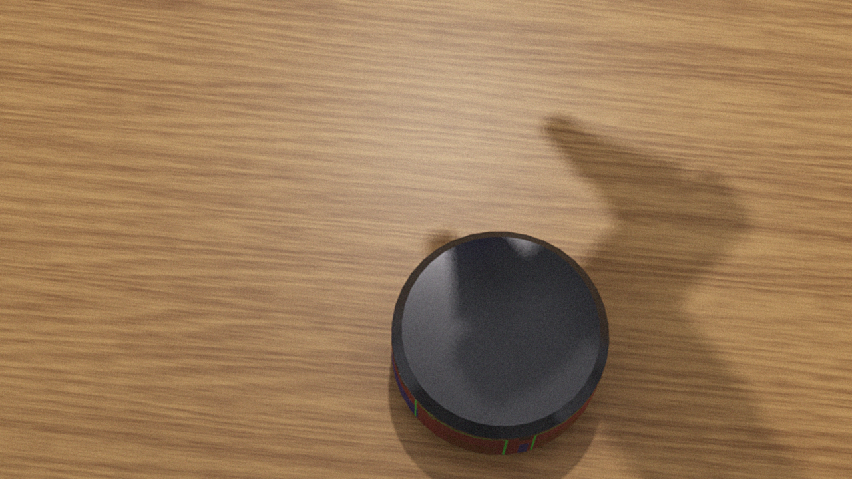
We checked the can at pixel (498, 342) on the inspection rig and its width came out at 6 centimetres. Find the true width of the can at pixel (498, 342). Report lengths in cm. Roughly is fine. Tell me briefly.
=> 6 centimetres
